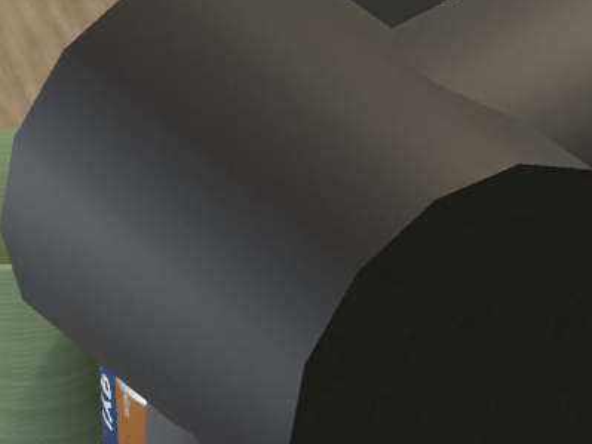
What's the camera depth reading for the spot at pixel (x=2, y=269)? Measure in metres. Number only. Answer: 1.805
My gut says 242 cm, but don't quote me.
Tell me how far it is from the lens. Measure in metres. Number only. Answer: 1.805
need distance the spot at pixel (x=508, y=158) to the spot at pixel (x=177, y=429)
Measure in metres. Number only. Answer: 0.107
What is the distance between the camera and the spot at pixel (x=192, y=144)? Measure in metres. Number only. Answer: 1.191
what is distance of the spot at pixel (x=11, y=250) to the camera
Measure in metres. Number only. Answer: 1.242
